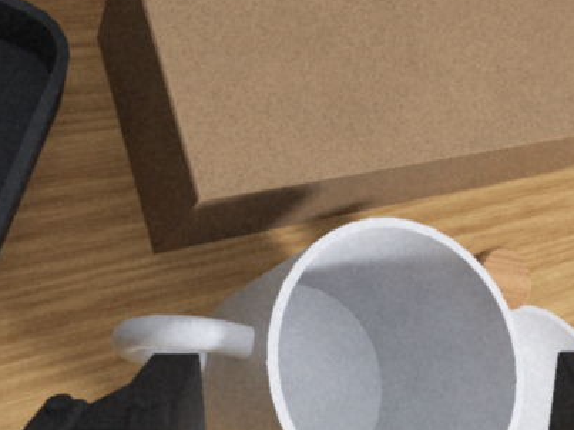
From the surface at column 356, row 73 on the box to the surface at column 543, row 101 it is 9.2 cm.
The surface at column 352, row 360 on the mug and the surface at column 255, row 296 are 9.3 cm apart.
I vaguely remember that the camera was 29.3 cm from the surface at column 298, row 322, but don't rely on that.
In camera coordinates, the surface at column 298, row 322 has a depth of 29.2 cm.
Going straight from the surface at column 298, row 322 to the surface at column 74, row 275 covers 9.3 cm.
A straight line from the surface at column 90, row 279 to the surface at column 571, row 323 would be 24.5 cm long.
